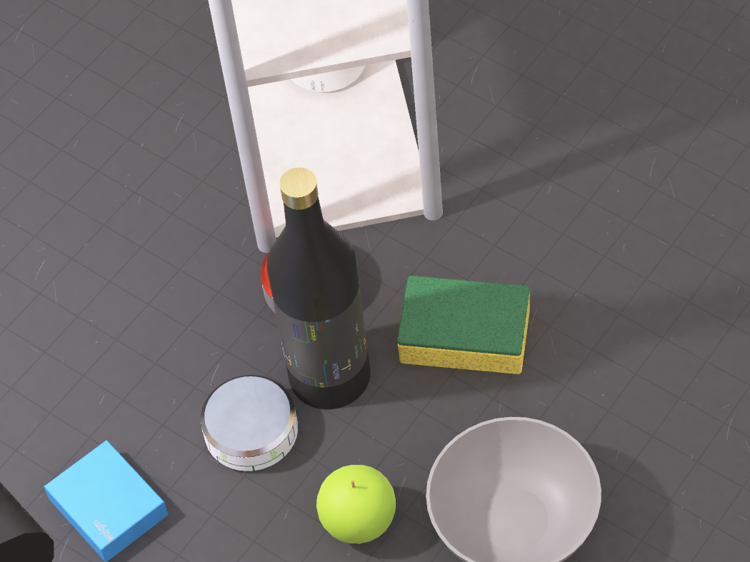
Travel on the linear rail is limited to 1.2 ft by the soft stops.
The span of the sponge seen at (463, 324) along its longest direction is 0.4 ft.
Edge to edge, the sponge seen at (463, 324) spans 0.3 ft.
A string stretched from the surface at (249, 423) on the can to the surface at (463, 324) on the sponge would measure 0.7 ft.
